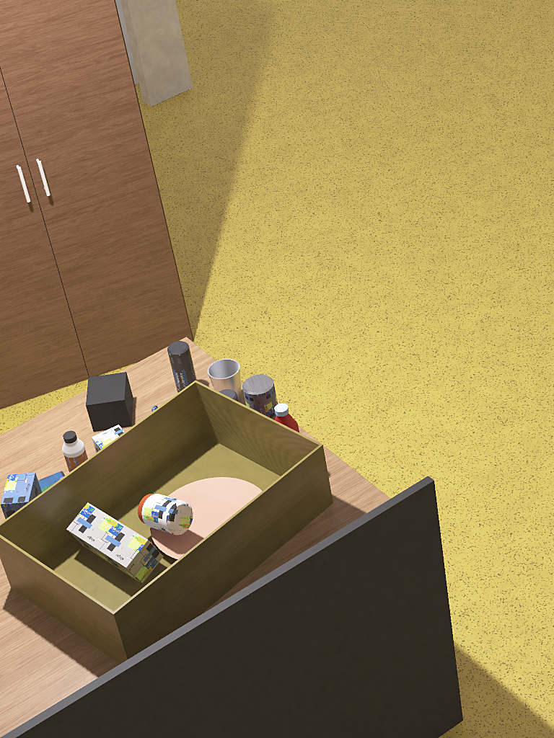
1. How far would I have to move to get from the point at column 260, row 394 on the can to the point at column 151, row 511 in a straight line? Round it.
About 0.4 m
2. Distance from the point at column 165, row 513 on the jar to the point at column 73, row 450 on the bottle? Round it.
About 0.4 m
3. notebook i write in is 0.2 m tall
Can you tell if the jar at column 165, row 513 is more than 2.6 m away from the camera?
Yep
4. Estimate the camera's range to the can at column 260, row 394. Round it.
About 3.5 m
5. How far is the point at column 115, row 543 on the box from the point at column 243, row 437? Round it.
About 0.4 m
